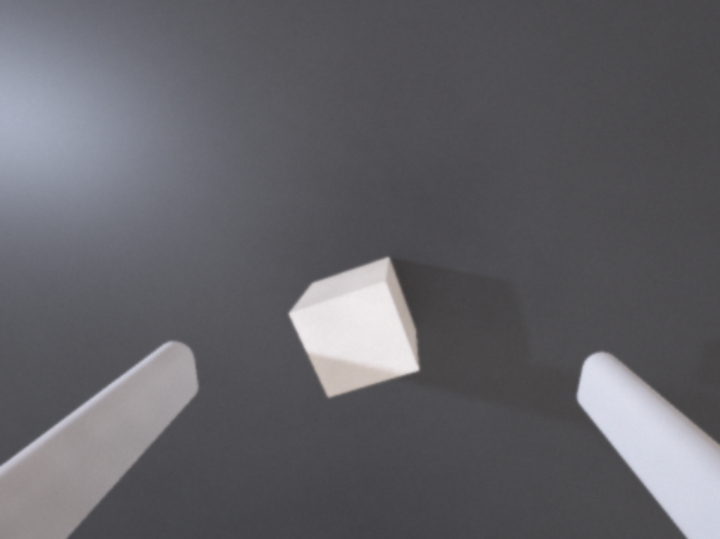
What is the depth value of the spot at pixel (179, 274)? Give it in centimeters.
14.4 centimetres
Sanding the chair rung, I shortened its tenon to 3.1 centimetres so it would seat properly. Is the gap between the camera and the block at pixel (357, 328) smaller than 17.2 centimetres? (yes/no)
Yes
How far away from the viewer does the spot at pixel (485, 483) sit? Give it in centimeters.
15.3 centimetres
